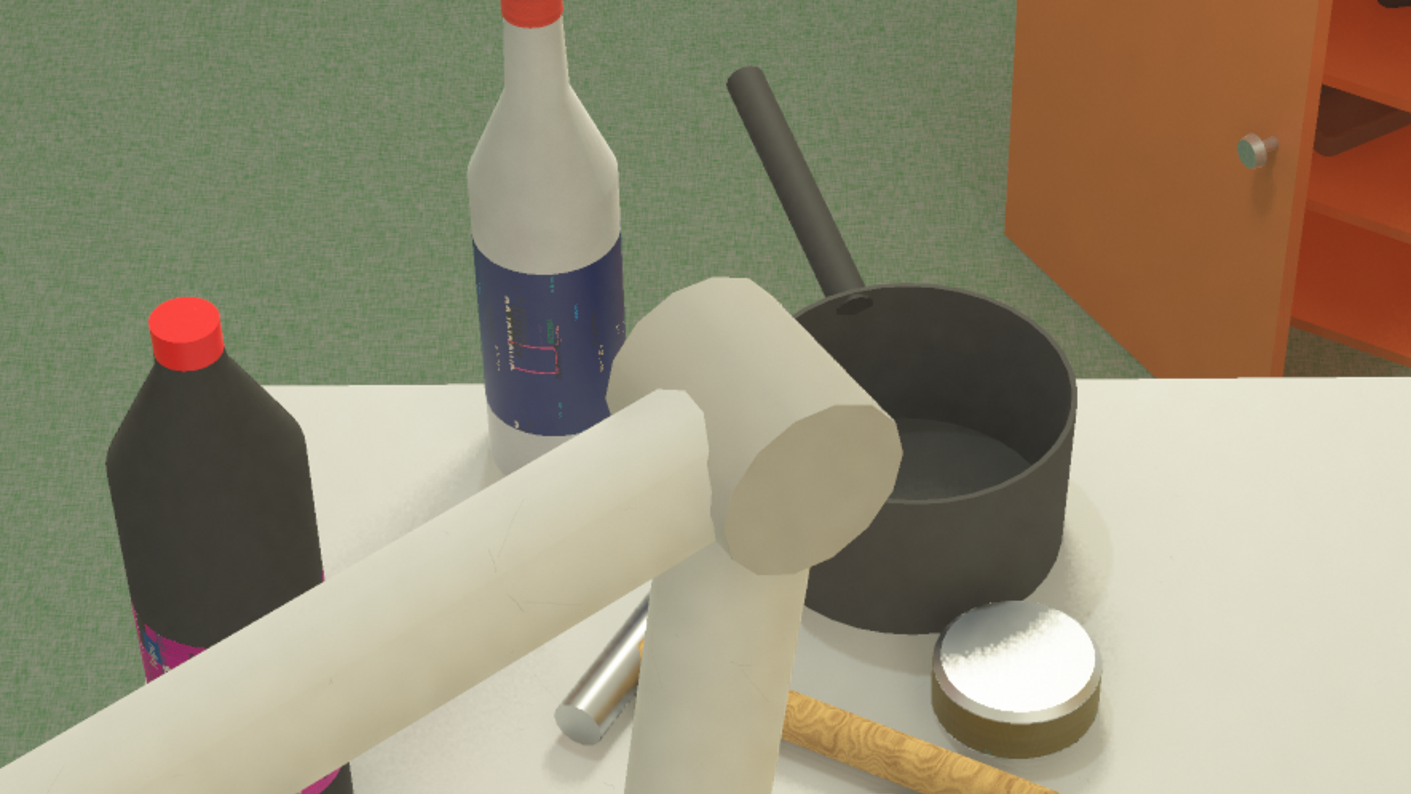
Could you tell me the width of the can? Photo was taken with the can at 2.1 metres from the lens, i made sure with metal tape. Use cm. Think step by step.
Depth ≈ 210.0 cm (from the question)
Endpoints: (933, 675), (1100, 685)
Span in pixels = √((1100 − 933)² + (685 − 675)²) = 167 px
Focal length ≈ 3520 px
Physical span = depth × span in pixels / focal length = 210.0 × 167 / 3520 = 10.0 cm
